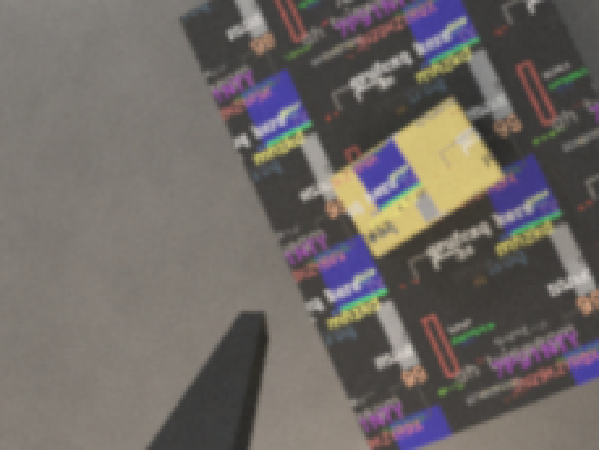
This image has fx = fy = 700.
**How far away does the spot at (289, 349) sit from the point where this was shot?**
That's 38.9 centimetres.

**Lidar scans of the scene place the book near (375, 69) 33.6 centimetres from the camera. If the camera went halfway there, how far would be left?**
Going by the figure you gave, it's 16.8 centimetres.

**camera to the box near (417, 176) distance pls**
It's 30.5 centimetres away.

